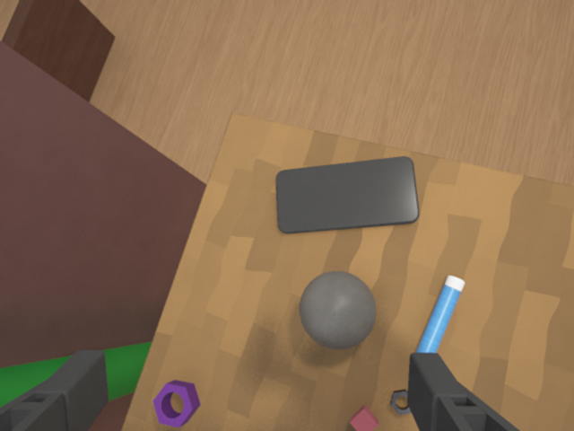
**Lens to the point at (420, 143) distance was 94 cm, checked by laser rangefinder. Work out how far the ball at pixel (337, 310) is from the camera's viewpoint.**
25.6 cm

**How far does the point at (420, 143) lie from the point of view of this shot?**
94 cm

